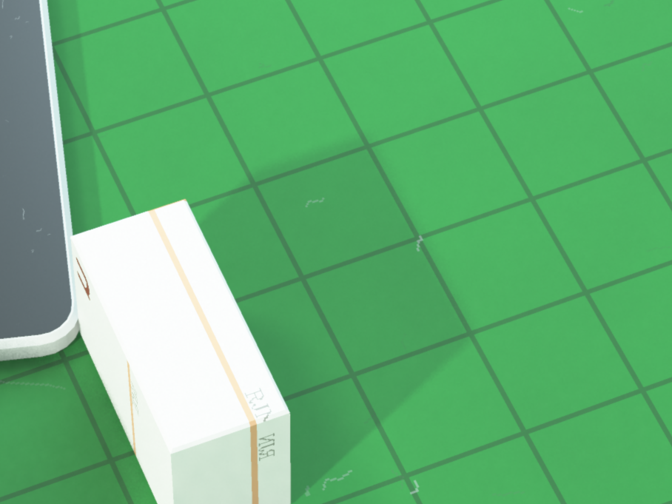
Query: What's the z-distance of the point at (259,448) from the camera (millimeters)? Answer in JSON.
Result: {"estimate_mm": 794}
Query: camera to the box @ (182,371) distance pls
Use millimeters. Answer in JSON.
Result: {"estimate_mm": 793}
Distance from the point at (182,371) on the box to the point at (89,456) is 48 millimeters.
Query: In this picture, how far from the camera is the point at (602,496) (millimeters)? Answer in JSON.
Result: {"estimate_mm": 821}
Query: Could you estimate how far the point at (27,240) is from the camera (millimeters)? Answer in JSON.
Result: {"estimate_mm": 854}
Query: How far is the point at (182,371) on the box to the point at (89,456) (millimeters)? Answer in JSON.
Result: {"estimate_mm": 48}
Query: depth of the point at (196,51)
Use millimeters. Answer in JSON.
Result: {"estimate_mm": 901}
